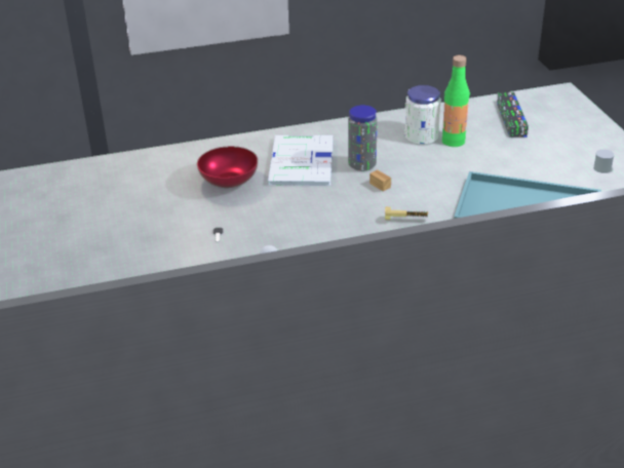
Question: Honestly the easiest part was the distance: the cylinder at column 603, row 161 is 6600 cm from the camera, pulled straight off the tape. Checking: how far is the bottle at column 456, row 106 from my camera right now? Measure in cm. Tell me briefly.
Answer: Looks like 234 cm.

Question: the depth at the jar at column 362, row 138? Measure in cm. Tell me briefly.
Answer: The depth is 226 cm.

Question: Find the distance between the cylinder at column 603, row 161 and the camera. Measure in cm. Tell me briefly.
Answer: About 227 cm, going by the photo. Is 6600 cm a typo?

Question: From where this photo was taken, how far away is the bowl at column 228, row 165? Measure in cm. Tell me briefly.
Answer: Estimated at 233 cm.

